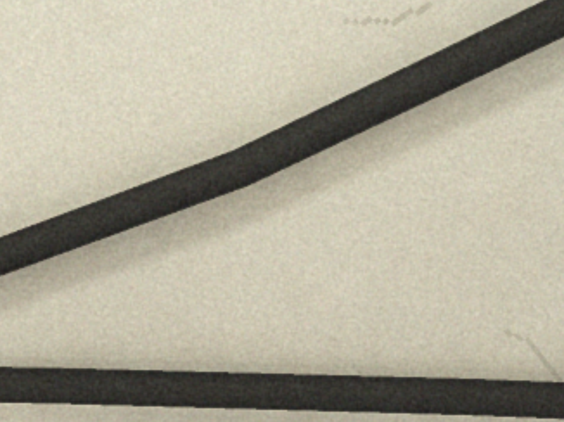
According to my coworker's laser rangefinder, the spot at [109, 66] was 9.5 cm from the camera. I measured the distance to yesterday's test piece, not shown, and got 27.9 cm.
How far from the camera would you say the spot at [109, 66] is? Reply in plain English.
The spot at [109, 66] sits 9.5 cm from the camera.

